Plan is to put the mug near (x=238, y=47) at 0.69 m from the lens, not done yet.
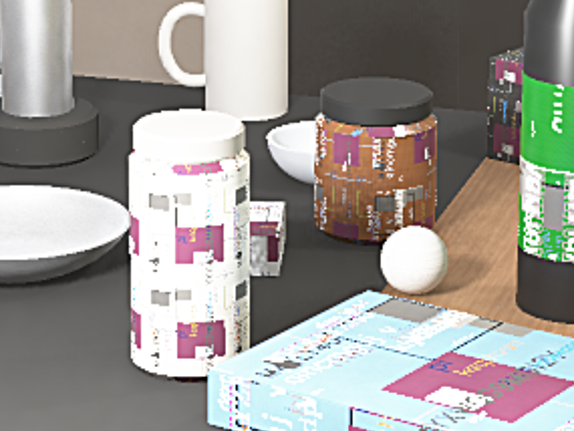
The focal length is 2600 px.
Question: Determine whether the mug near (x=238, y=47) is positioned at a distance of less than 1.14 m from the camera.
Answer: no

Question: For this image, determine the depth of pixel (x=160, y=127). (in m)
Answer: 1.48

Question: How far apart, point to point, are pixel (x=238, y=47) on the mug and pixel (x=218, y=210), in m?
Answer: 0.56

